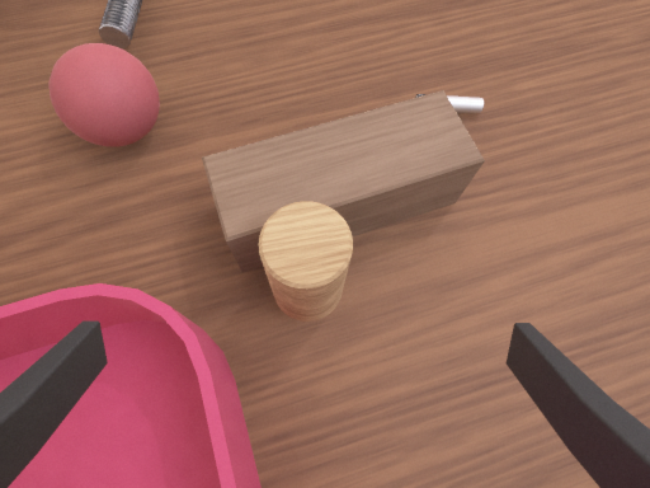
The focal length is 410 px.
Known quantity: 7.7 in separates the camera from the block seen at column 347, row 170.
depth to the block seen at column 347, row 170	7.7 in
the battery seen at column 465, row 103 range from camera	10.3 in
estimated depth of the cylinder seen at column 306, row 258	6.2 in
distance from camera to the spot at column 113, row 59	8.4 in
